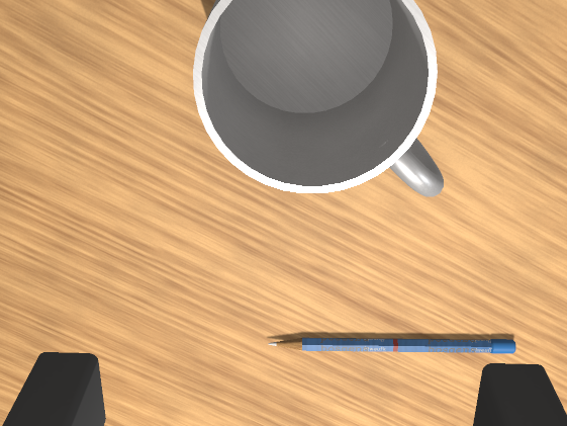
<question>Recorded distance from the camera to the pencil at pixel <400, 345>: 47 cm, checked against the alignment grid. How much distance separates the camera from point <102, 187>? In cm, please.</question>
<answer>About 42.9 cm</answer>
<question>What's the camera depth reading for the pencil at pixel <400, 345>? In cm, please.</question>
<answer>47 cm</answer>
